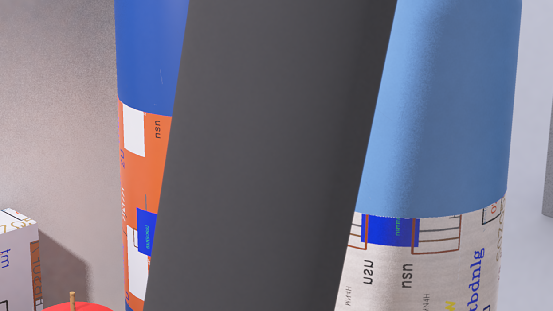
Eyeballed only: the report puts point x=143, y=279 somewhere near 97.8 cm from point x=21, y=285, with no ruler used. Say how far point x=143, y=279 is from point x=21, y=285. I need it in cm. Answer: 6.8 cm
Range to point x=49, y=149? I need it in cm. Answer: 63.7 cm
